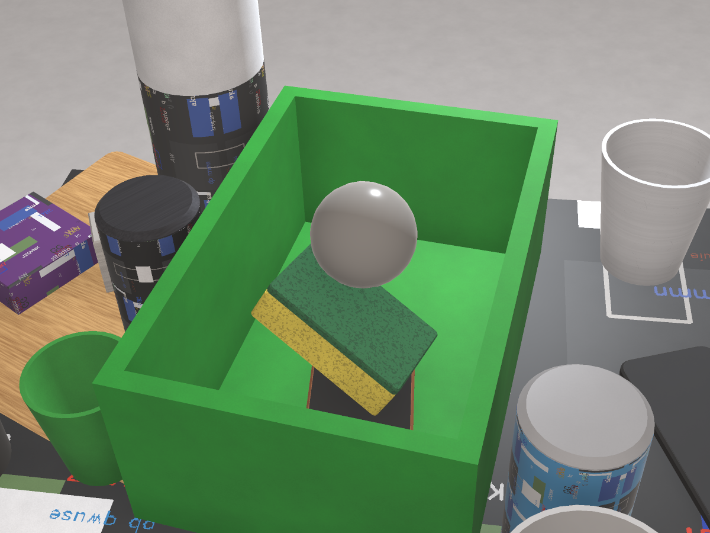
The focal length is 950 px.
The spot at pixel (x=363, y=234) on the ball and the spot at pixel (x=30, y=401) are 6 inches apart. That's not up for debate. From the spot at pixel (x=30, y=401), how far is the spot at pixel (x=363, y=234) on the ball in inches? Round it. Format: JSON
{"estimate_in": 6}
